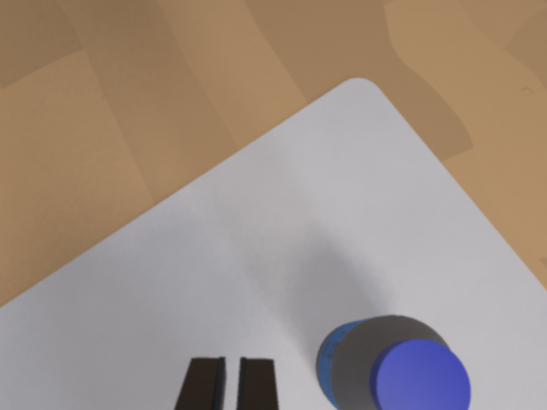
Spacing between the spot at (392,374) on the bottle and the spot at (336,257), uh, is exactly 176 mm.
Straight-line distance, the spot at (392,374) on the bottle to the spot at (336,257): 176 mm.
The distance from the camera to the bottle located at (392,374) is 226 mm.
